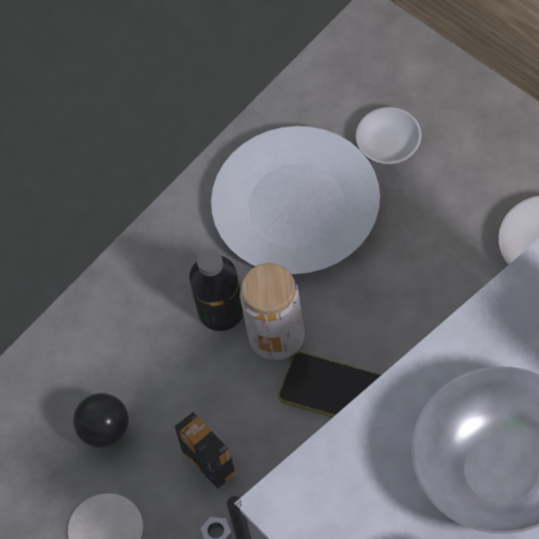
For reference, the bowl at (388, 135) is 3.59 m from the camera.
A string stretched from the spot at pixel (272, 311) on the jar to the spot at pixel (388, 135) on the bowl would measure 0.45 m.
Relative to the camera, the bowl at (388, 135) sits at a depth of 3.59 m.
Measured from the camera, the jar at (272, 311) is 3.27 m away.
